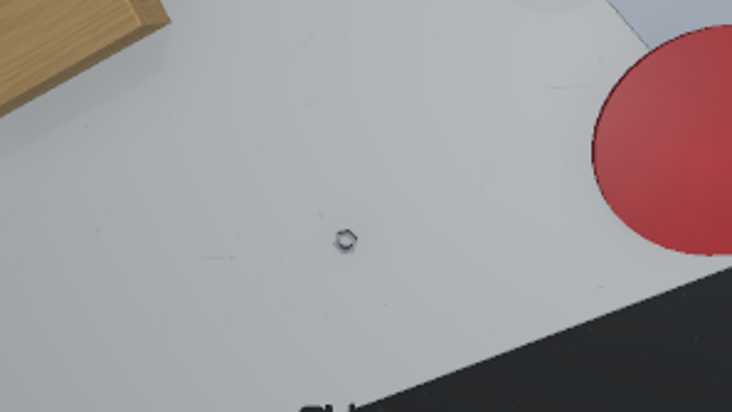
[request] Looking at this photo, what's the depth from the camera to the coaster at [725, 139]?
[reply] Approximately 264 mm
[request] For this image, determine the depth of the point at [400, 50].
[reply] Approximately 261 mm
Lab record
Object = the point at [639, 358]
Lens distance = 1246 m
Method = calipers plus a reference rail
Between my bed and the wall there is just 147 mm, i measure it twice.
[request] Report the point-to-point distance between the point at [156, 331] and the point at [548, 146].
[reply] Approximately 208 mm
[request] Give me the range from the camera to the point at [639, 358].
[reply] I think there's been a mix-up: it looks like 1246 mm, not 1246 m.
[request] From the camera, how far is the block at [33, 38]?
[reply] Approximately 227 mm
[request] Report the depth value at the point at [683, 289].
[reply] Approximately 1199 mm
